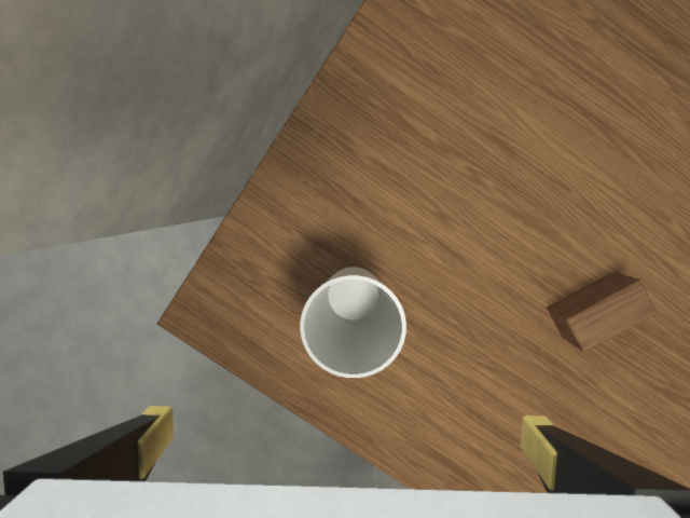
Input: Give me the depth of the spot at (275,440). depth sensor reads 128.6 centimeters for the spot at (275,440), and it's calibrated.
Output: 128.6 centimeters
